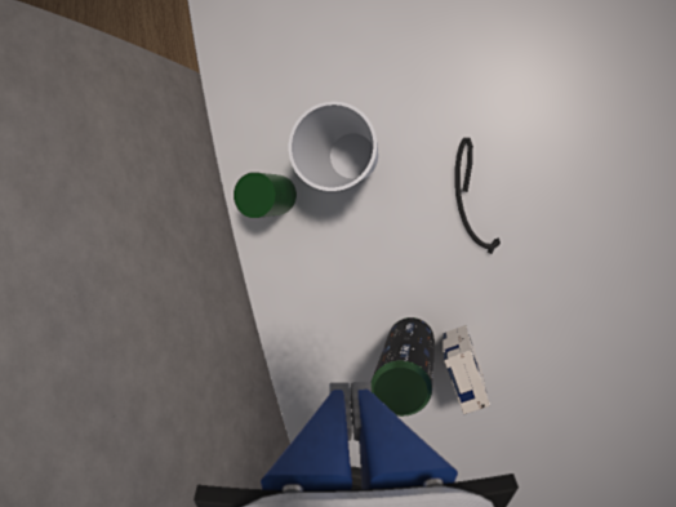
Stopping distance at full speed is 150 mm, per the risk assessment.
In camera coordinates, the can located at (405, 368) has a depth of 317 mm.
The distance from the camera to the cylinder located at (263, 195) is 399 mm.
